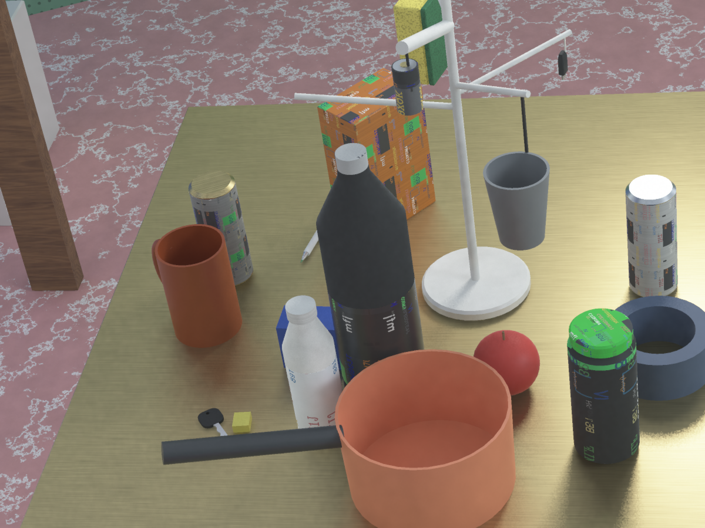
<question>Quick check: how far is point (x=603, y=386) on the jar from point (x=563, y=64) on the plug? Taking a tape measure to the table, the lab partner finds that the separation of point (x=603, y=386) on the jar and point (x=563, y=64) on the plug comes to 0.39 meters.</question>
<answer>Straight line: 0.39 meters.</answer>
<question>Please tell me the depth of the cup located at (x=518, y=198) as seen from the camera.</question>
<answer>The depth is 1.73 meters.</answer>
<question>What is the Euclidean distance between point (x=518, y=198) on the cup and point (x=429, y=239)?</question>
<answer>0.33 meters</answer>
